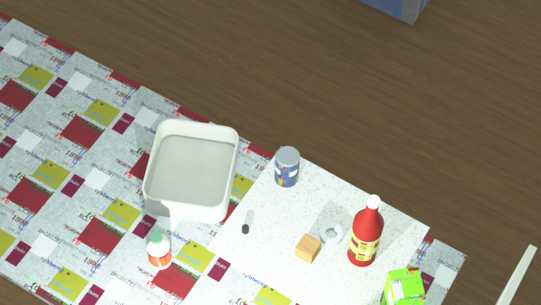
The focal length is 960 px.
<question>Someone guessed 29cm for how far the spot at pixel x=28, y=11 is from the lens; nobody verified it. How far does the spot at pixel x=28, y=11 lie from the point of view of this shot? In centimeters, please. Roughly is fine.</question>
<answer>approx. 406cm</answer>
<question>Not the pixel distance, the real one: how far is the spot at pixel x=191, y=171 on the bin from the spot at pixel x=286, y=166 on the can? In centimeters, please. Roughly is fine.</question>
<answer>approx. 29cm</answer>
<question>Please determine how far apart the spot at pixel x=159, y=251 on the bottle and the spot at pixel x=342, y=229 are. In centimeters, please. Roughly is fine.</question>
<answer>approx. 50cm</answer>
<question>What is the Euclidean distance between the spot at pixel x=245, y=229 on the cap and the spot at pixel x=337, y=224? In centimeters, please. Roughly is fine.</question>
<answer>approx. 25cm</answer>
